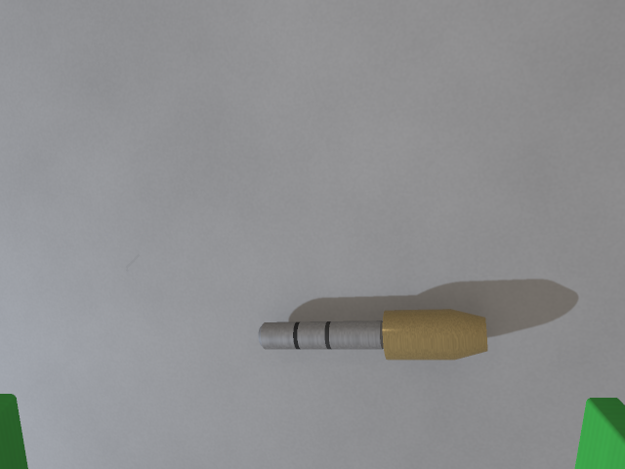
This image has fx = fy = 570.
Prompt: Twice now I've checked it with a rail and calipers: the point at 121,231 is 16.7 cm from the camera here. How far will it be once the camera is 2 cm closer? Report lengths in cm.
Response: 14.7

